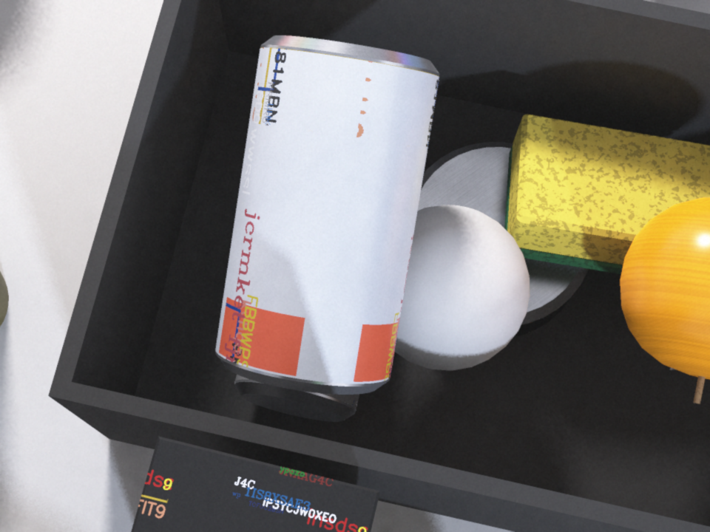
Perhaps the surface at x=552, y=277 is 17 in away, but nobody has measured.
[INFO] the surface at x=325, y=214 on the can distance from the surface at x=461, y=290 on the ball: 3 in
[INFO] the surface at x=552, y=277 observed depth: 21 in
